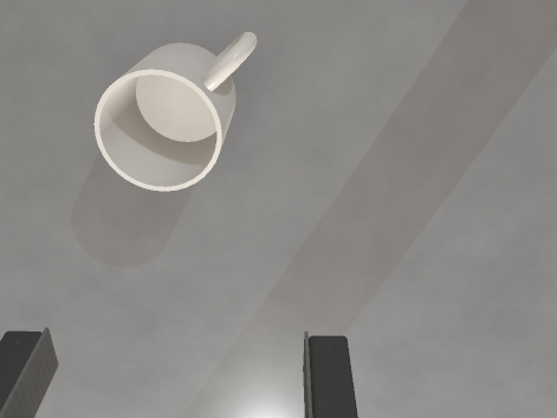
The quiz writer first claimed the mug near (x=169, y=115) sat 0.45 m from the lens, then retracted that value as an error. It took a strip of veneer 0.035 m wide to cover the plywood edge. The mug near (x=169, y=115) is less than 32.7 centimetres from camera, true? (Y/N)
N
